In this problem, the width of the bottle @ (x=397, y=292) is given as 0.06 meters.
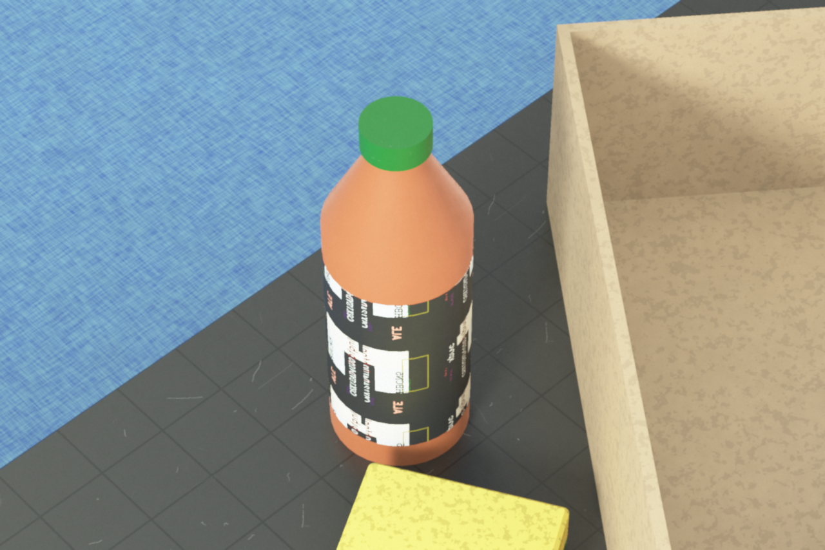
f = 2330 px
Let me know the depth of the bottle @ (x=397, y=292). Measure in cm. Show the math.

Actual span = 6.0 cm (as stated)
Endpoints: (323, 280), (472, 280)
Span in pixels = 472 - 323 = 149 px
Depth = focal length · actual span / span in pixels = 2330 · 6.0 / 149 = 93.8 cm
